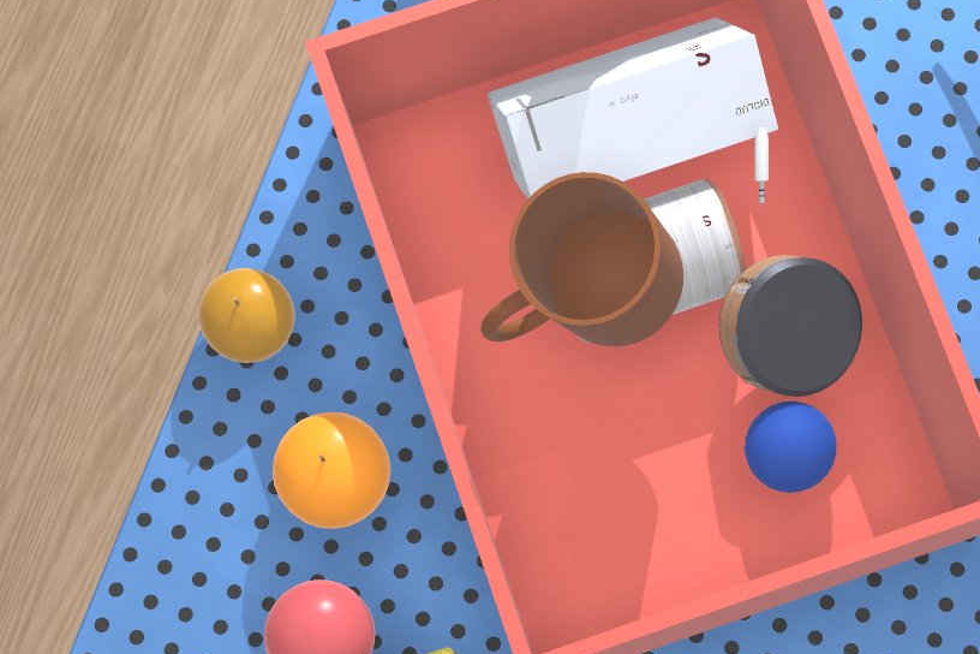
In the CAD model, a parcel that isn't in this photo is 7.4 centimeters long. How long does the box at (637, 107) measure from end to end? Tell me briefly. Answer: Estimated 16.3 centimeters.
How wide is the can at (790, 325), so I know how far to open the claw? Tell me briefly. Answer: Probably around 8.8 centimeters.
